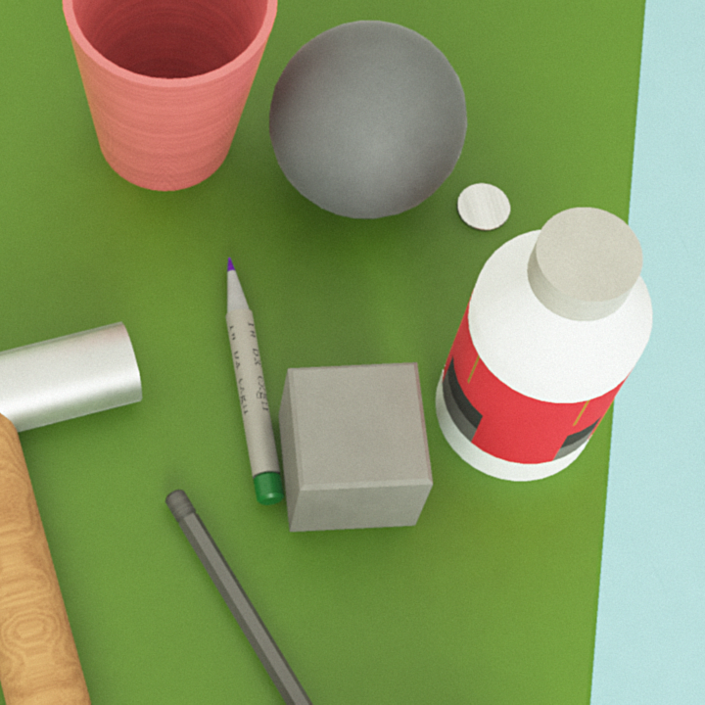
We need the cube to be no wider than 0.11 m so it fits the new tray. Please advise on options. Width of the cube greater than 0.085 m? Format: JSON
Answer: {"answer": false}
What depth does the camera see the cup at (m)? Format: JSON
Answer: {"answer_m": 0.592}
